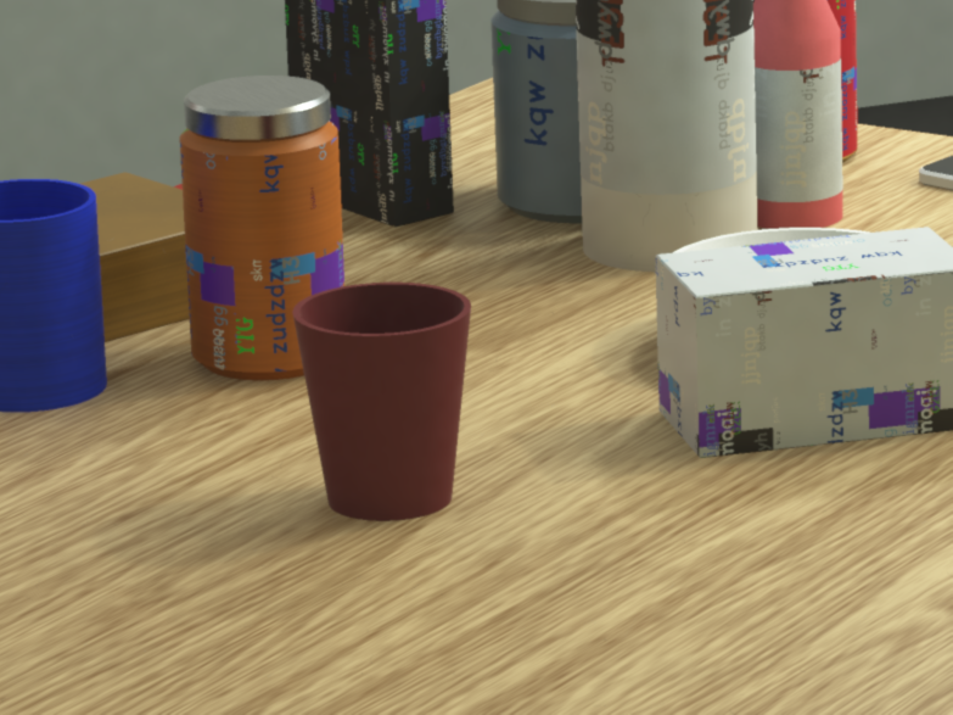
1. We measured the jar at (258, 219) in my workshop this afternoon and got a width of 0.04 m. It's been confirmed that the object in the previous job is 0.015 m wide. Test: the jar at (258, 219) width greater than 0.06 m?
No.
